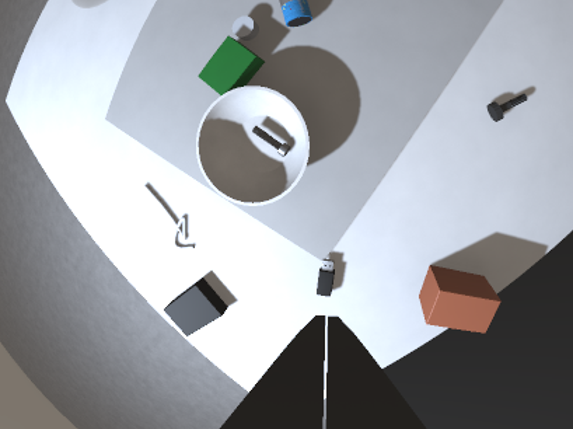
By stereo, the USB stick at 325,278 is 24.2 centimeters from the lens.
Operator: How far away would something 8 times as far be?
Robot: 193.6 centimeters
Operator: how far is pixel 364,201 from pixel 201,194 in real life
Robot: about 13.6 centimeters
